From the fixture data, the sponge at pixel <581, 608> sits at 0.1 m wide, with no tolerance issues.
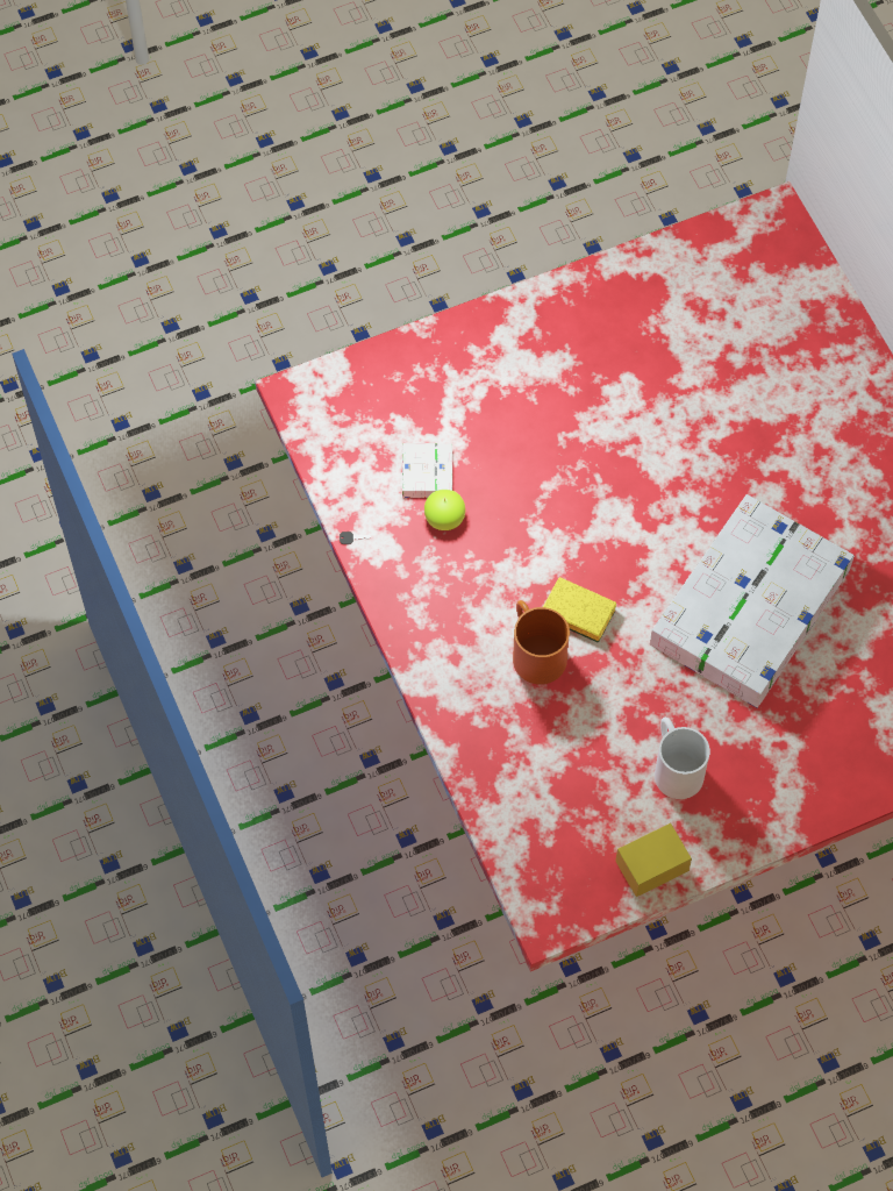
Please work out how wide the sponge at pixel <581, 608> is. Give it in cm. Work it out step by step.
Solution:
Physical size ≈ 10.0 cm, as given
So the width is 10.0 cm.
